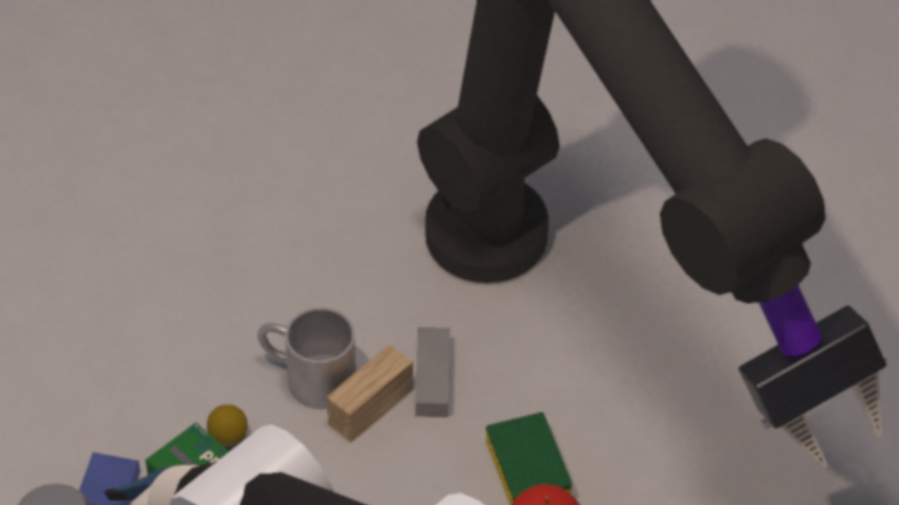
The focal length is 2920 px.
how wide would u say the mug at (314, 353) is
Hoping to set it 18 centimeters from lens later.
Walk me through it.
Distance ≈ 301.0 cm
Endpoints: (288, 370), (354, 329)
Apparent size = √((354 − 288)² + (370 − 329)²) = 78 px
Actual size = distance × apparent size ÷ focal length = 301.0 × 78 ÷ 2920 = 8.0 cm
